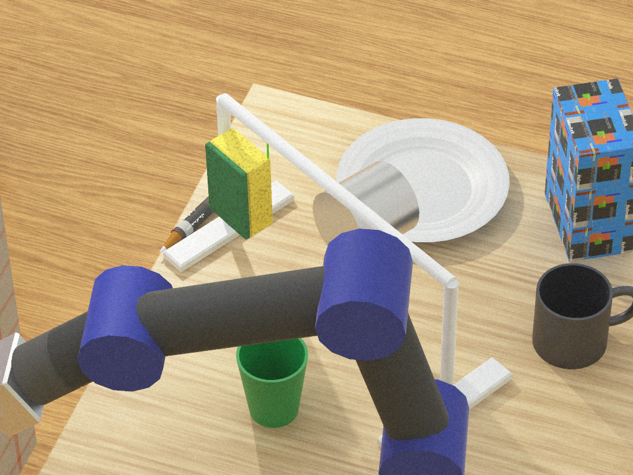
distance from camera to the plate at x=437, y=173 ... 2.7 meters
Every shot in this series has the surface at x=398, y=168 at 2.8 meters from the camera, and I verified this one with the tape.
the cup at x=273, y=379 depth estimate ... 2.6 meters
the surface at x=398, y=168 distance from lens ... 2.8 meters
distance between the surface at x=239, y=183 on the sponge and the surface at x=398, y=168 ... 0.3 meters
